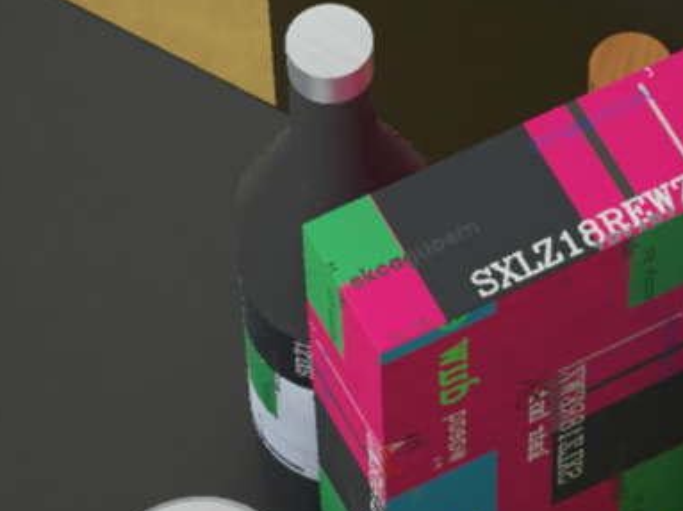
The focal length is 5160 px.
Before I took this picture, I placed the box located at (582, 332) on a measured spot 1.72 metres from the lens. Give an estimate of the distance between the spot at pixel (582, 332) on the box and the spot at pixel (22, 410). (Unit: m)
0.32 metres

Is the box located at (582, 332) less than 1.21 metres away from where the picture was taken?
nope

